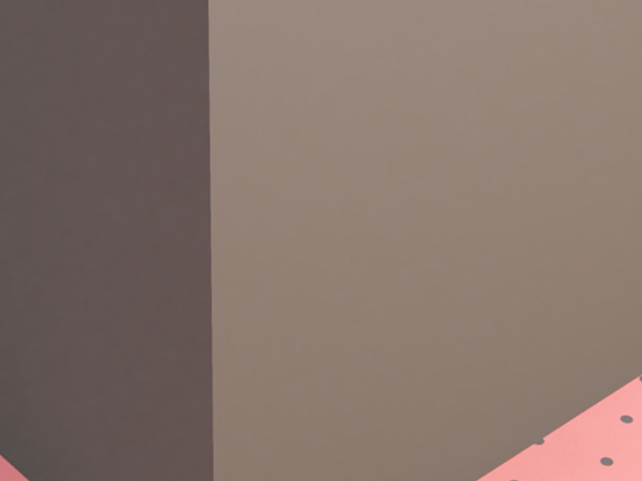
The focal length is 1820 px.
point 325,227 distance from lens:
43 cm
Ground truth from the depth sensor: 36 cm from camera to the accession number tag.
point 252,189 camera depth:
40 cm
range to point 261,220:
41 cm
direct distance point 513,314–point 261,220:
12 cm
